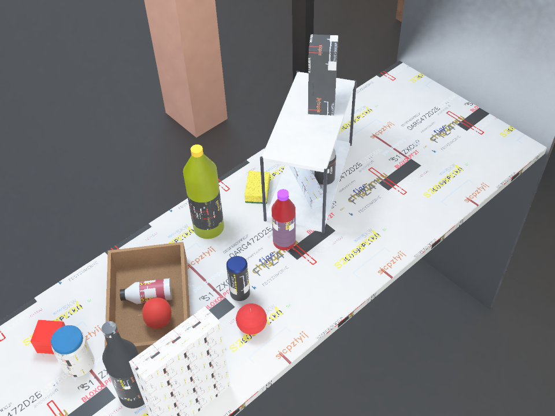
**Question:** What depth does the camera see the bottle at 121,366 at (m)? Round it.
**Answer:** 1.5 m

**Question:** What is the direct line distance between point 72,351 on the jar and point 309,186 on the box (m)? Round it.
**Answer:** 0.8 m

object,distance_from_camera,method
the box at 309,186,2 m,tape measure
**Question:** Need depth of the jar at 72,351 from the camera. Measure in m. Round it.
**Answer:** 1.6 m

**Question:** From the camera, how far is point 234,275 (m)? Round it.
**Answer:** 1.7 m

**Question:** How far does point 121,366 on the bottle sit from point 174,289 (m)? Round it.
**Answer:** 0.4 m

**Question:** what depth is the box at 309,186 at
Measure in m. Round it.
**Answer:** 2 m

